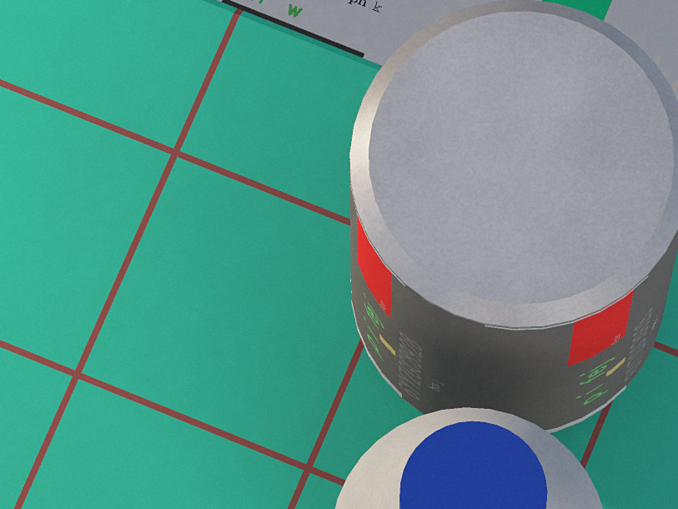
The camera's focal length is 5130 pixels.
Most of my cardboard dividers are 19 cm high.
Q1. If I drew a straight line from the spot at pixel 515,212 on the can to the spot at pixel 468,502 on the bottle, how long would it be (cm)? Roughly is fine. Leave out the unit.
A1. 9

